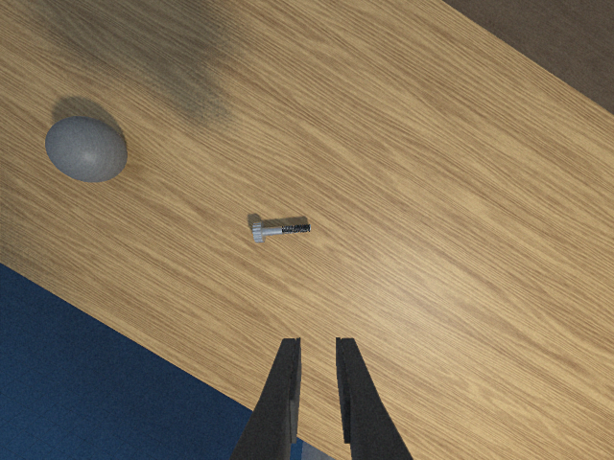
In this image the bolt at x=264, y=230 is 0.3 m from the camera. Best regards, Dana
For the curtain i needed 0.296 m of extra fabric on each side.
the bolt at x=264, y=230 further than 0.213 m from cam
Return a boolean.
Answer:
True
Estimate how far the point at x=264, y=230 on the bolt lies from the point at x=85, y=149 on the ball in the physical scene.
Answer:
0.182 m
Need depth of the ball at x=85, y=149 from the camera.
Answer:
0.254 m
